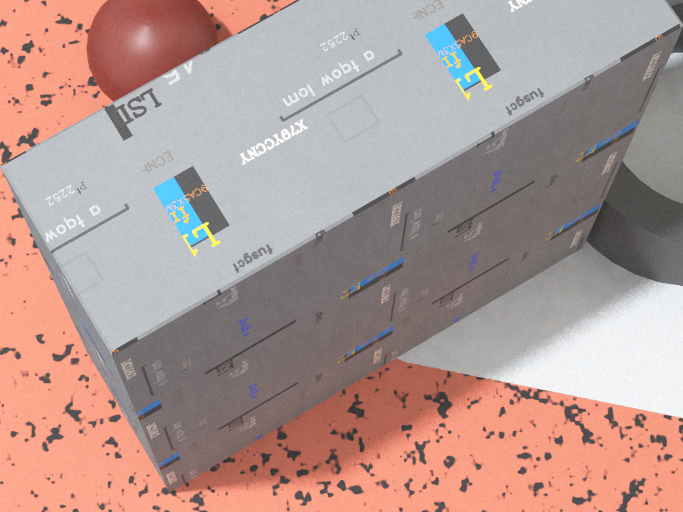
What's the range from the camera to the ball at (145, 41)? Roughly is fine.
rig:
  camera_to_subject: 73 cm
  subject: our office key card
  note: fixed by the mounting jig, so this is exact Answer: 69 cm.
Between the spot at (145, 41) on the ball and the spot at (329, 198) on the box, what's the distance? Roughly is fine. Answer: 20 cm.
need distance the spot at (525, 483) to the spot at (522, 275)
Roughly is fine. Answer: 7 cm.
